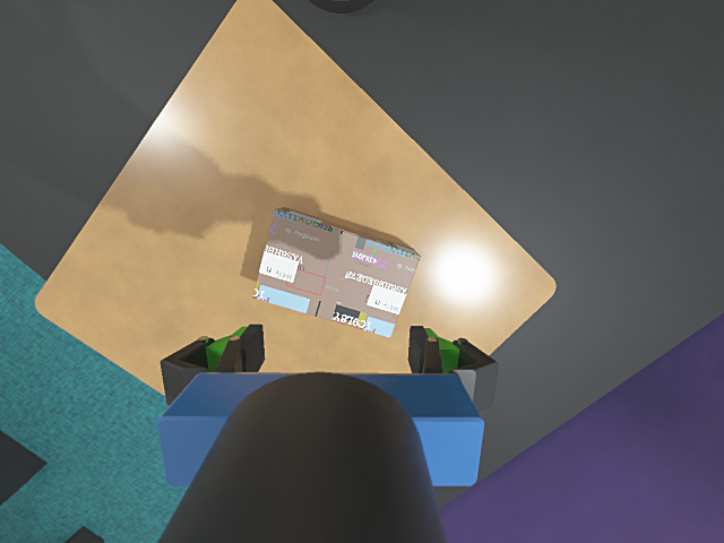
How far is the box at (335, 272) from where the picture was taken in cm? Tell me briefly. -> Maybe 28.3 cm.
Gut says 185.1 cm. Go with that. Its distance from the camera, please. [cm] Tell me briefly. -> About 28.3 cm from the camera.
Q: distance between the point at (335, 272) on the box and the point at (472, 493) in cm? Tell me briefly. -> Estimated: 56.6 cm.
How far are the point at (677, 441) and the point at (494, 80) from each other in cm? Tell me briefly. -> ~54.5 cm
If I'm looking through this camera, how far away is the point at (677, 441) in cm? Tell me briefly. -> Looks like 44 cm.
